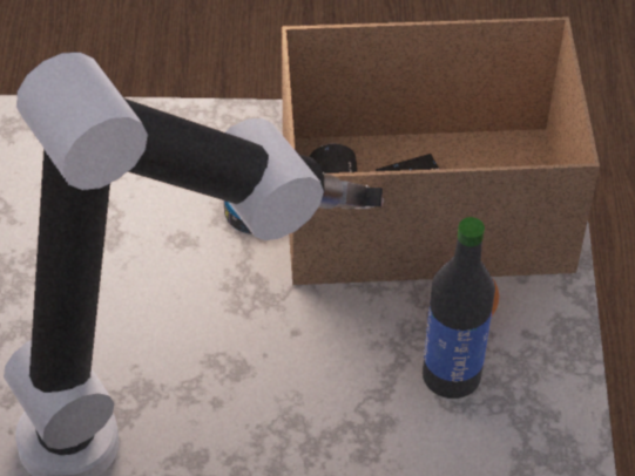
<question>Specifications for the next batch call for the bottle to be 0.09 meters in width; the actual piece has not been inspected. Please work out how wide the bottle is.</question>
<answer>Roughly 0.07 meters.</answer>
